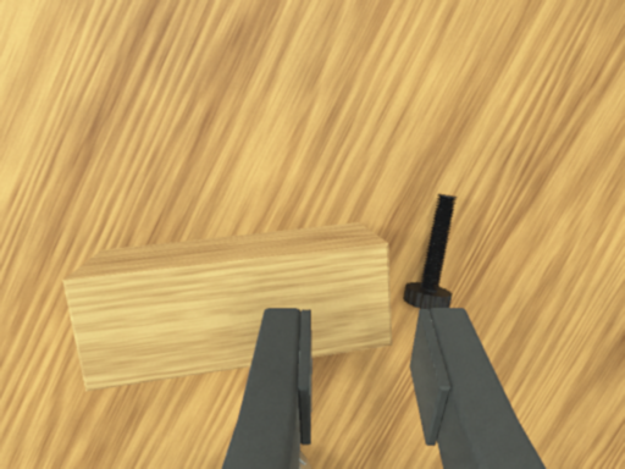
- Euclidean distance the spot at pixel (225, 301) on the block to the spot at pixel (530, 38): 19.7 centimetres
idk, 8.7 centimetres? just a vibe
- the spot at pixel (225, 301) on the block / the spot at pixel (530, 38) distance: 19.7 centimetres
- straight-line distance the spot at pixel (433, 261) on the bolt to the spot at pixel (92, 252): 16.6 centimetres
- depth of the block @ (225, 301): 17.4 centimetres
